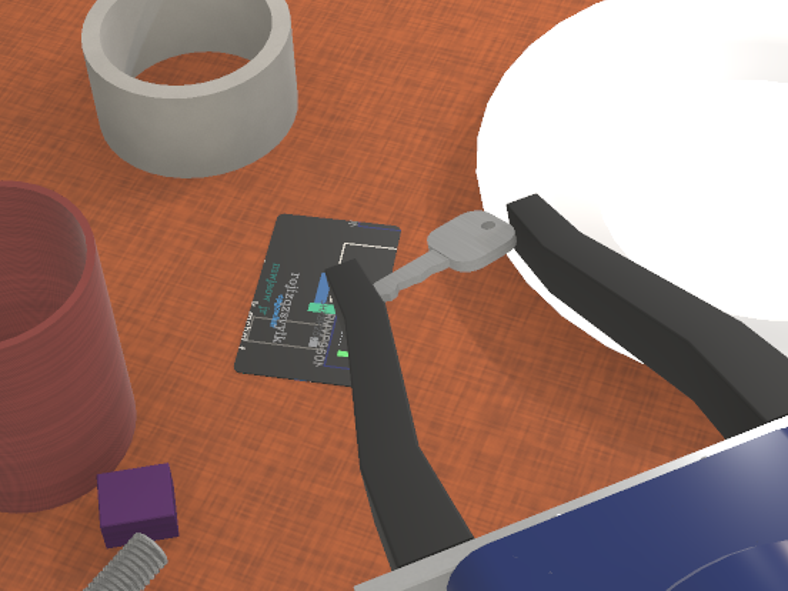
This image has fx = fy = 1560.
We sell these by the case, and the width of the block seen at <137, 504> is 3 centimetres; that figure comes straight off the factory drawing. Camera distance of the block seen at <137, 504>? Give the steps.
Physical size = 3.0 cm (given)
Edges: (99, 512), (175, 499)
Apparent size = √((175 − 99)² + (512 − 499)²) = 77 px
Distance from the camera = focal length × physical size / apparent size = 1560 × 3.0 / 77 = 60.8 cm
